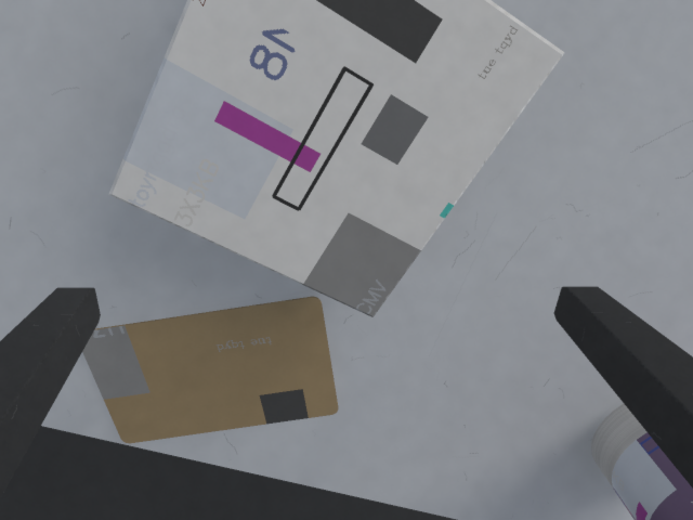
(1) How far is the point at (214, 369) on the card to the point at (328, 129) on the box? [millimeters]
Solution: ~105 mm
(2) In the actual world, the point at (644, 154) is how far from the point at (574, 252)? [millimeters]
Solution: Looks like 36 mm.
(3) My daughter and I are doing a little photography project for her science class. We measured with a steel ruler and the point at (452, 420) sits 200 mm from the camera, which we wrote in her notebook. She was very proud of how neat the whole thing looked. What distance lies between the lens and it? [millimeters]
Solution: That's 200 mm.
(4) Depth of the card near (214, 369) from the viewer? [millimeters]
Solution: Depth: 176 mm.
